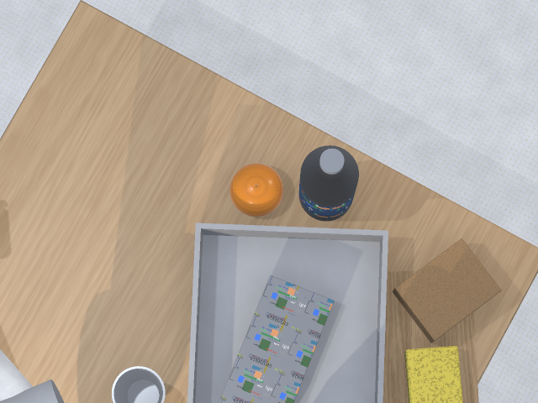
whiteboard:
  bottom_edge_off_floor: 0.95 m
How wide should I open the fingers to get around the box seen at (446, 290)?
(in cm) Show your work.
Depth ≈ 262.4 cm
Opposite edges: (411, 317), (481, 264)
Apparent size = √((481 - 411)² + (317 - 264)²) = 88 px
Focal length ≈ 1940 px
True size = depth × apparent size / focal length = 262.4 × 88 / 1940 = 11.9 cm
